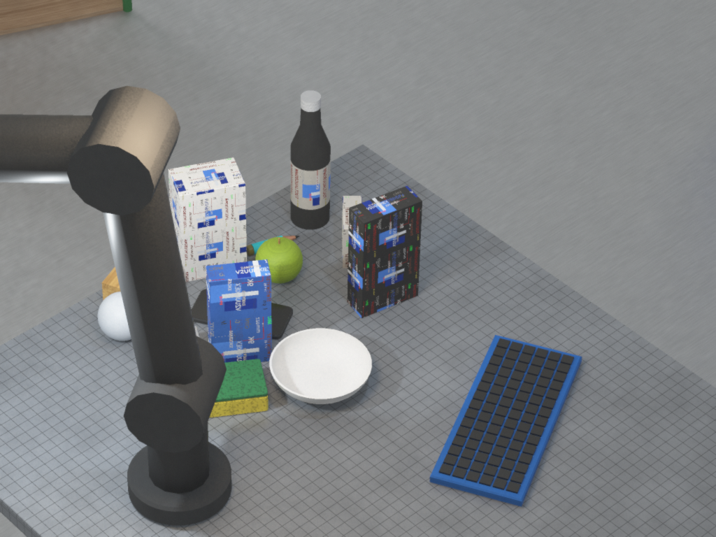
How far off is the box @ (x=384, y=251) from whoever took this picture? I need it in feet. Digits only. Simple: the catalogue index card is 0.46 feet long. 11.1
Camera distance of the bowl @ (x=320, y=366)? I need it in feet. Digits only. 11
